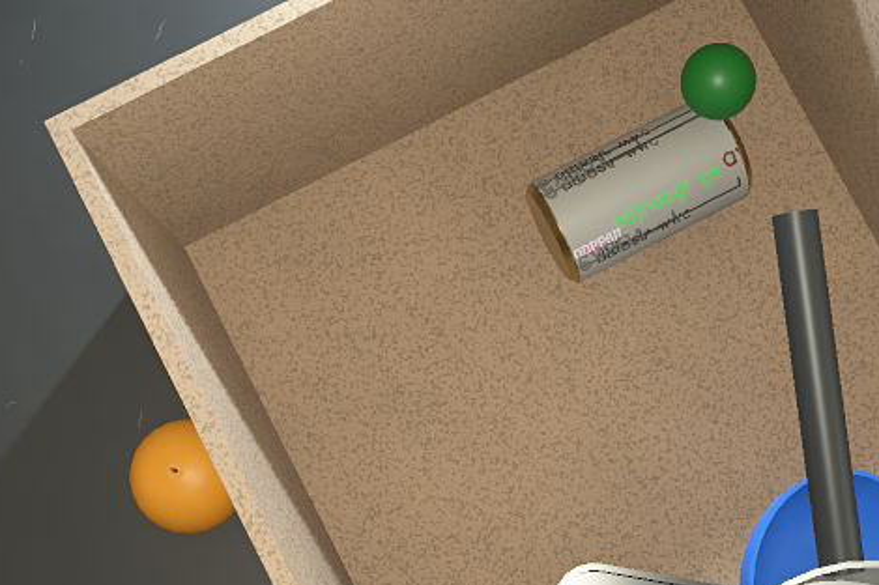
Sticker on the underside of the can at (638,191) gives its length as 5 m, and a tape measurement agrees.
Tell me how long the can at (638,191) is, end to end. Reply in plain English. That 5 m doesn't fit this picture. I'd estimate 5 inches.
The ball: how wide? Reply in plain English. The ball: about 1.6 inches.
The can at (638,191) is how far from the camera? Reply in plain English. Depth: 32.6 inches.
